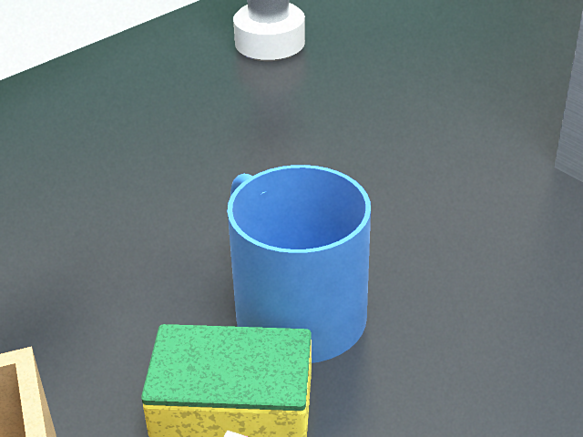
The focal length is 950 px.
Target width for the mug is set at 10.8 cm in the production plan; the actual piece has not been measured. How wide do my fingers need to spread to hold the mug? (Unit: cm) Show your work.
Depth ~ 58.9 cm
Endpoints: (231, 264), (368, 264)
Apparent size = 368 - 231 = 137 px
Real size = depth * apparent size / focal length = 58.9 * 137 / 950 = 8.5 cm
